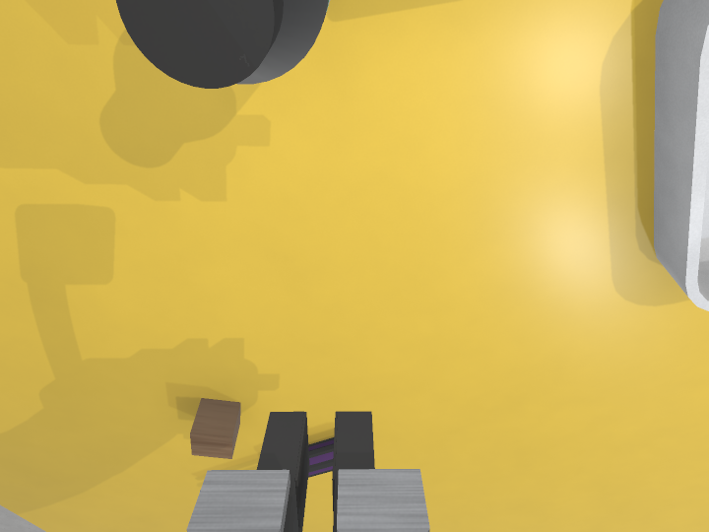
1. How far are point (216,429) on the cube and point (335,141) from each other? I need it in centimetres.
22 cm
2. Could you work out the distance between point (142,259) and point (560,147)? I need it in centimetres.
22 cm
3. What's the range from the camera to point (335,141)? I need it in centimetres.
21 cm
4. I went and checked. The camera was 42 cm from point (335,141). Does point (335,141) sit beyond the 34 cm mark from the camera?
Yes
